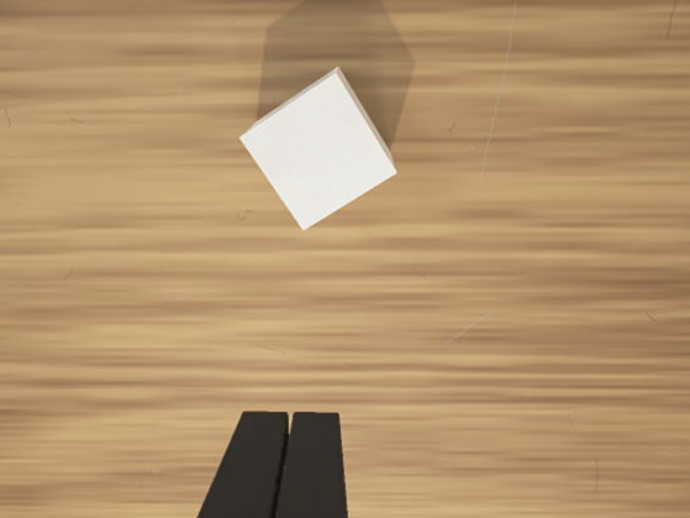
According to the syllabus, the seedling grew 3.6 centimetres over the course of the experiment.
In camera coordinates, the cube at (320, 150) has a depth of 18 centimetres.
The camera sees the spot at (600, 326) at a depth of 23 centimetres.
